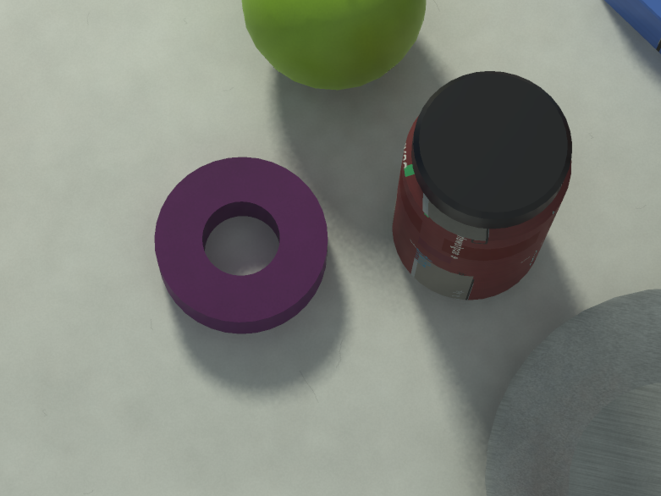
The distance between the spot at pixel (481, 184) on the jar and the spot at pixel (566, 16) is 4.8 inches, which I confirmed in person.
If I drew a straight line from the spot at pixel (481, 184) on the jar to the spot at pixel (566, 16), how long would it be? 4.8 inches
